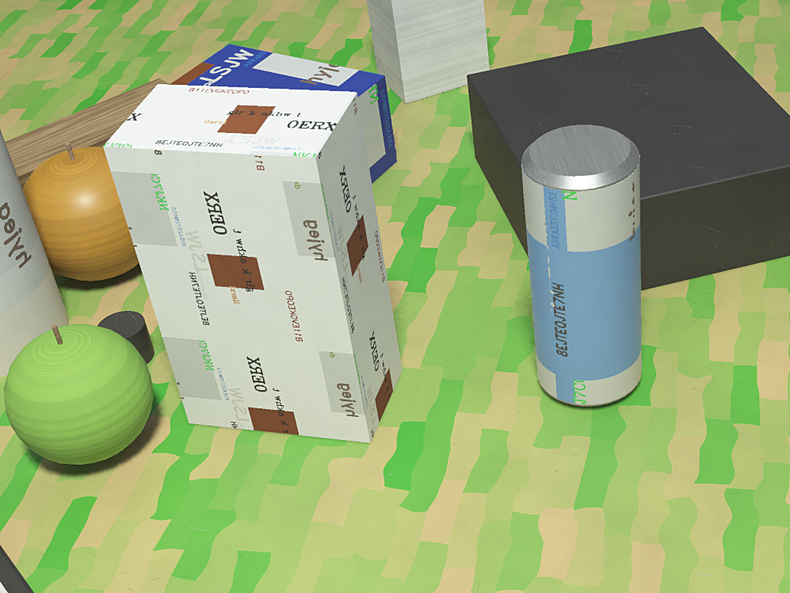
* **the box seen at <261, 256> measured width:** 0.112 m.
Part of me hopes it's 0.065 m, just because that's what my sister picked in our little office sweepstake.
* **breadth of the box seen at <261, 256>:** 0.112 m.
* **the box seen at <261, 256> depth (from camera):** 0.575 m.
